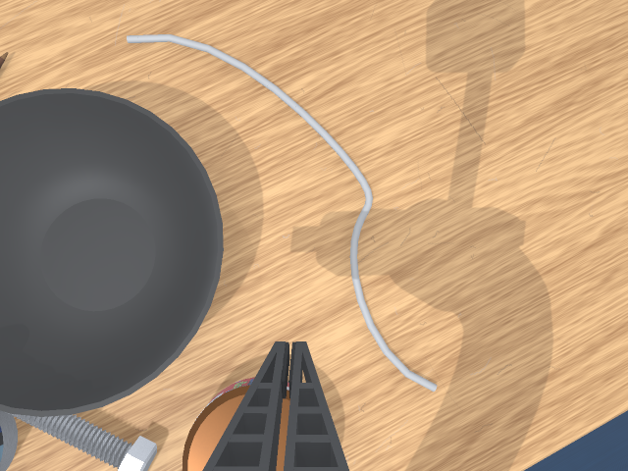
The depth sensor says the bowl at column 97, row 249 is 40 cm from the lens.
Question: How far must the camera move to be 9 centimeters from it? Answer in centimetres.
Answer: 31 centimeters

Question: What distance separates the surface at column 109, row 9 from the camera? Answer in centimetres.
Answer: 43.3 centimeters

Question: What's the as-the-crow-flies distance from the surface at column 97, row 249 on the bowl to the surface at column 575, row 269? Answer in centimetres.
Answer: 41 centimeters

